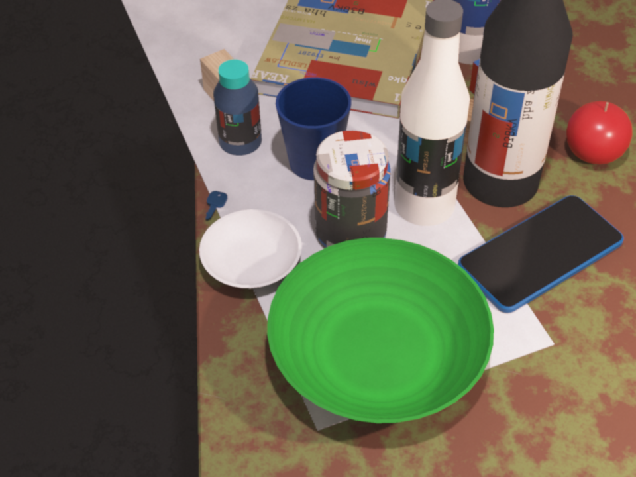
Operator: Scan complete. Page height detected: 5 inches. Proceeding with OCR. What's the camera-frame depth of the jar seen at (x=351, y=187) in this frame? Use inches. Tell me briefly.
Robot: Close to 34 inches.
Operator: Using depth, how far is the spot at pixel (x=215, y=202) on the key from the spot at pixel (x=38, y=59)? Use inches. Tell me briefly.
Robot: Roughly 56 inches.
